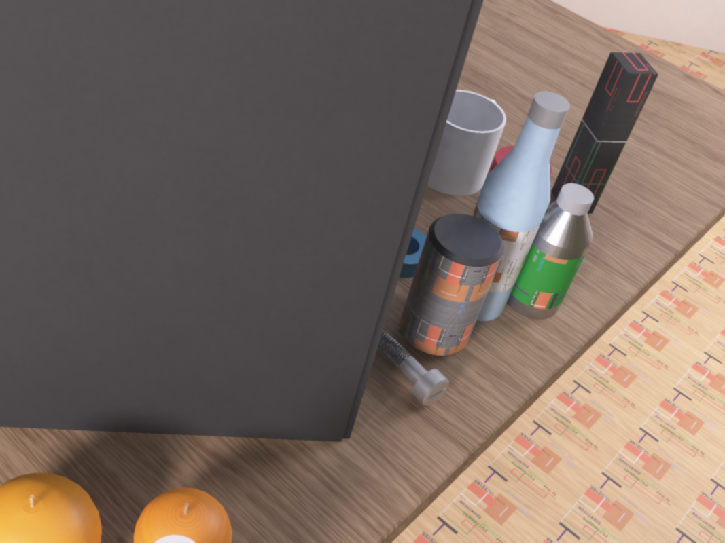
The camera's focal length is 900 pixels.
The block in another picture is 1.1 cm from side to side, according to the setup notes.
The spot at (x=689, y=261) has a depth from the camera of 217.4 cm.
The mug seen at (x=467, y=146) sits 96.9 cm from the camera.
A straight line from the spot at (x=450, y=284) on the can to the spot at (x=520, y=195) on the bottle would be 9.8 cm long.
